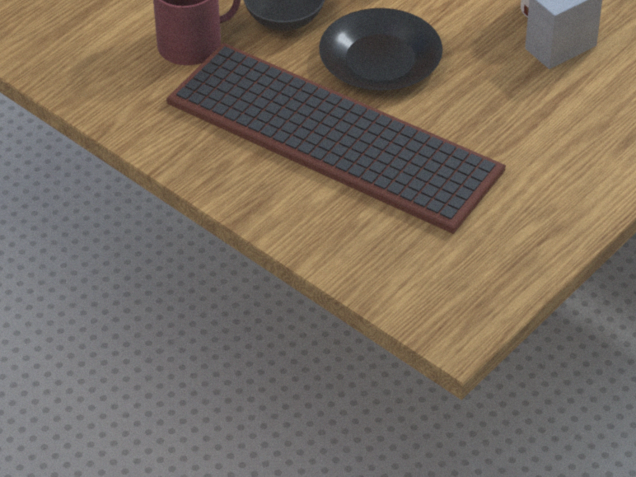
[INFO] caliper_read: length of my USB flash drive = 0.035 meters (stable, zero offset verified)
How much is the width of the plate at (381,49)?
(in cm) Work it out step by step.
Depth ≈ 257.4 cm
Opposite edges: (319, 49), (441, 49)
Size in the image = 441 - 319 = 122 px
Focal length ≈ 1920 px
Physical size = depth * size in the image / focal length = 257.4 * 122 / 1920 = 16.4 cm
